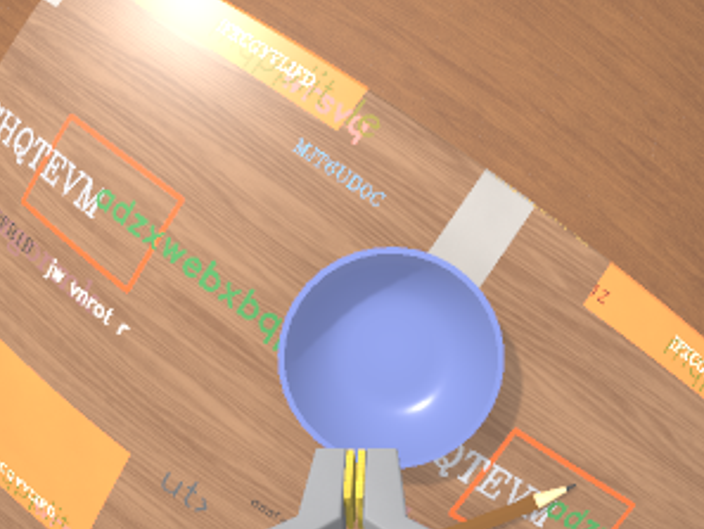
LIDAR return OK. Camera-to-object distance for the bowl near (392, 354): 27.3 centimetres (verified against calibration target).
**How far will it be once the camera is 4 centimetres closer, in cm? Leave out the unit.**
23.3

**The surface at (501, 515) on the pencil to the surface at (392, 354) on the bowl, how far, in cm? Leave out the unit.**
10.6

